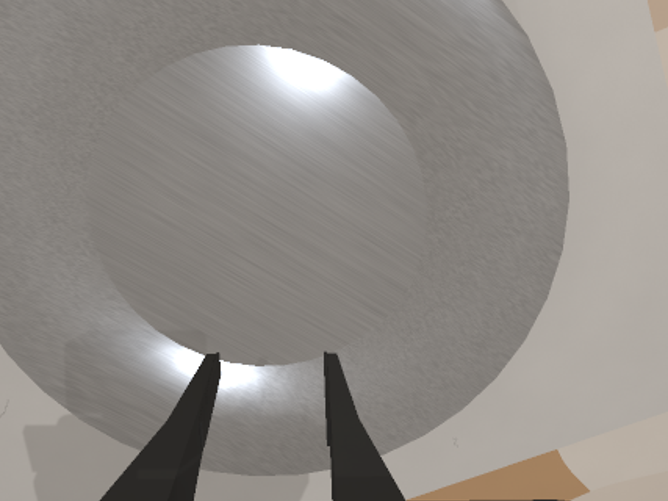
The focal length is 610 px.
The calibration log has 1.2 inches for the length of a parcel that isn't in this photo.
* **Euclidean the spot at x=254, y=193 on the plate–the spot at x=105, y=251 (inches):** 2.5
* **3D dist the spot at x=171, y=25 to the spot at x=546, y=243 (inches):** 5.8
